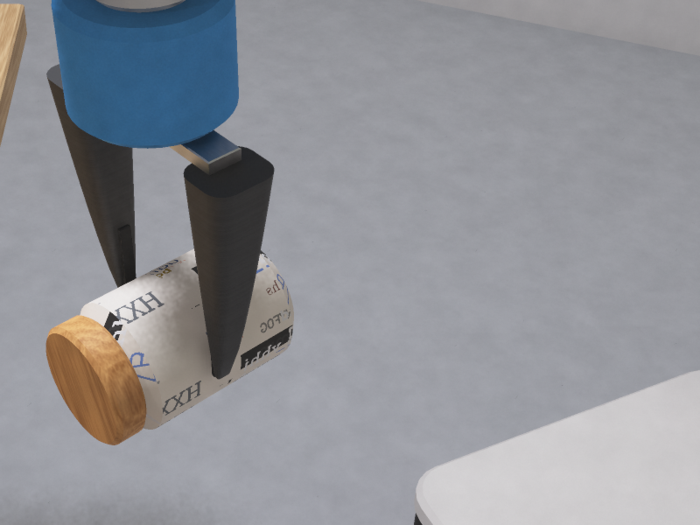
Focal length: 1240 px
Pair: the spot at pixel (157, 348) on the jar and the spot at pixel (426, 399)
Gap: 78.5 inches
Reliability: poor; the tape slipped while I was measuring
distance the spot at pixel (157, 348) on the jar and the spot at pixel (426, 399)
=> Approximately 58.9 inches
